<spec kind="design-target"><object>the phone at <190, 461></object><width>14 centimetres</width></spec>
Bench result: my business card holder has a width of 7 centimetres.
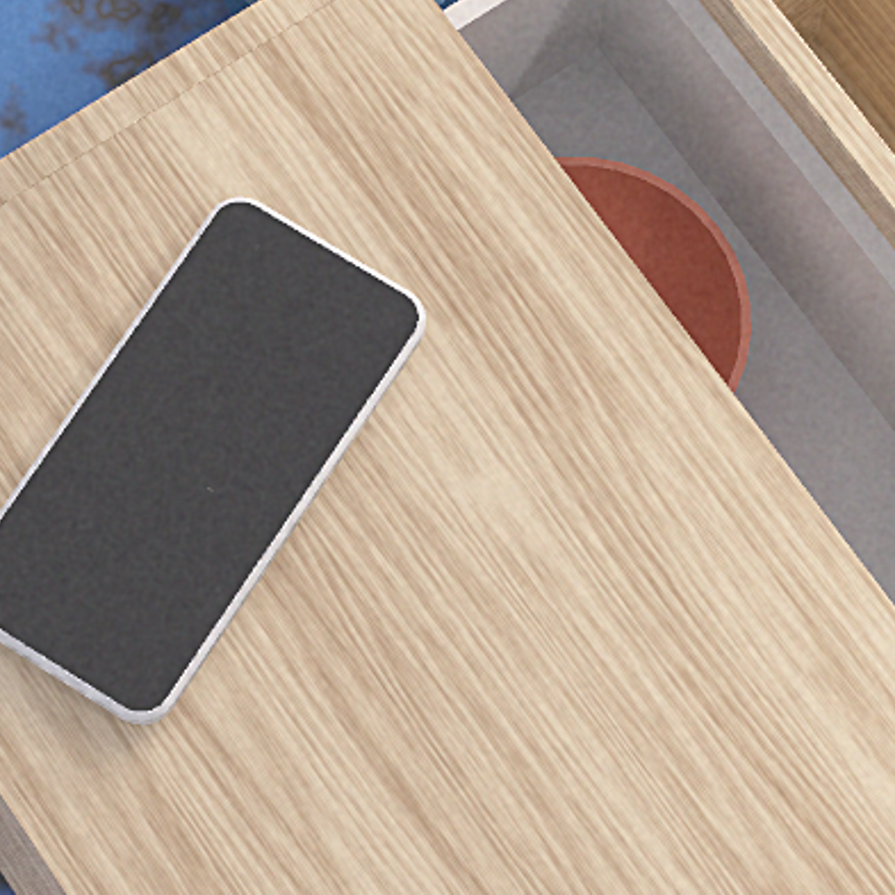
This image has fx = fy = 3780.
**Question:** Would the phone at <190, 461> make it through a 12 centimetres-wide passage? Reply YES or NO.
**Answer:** YES

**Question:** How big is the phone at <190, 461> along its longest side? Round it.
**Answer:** ~15 centimetres

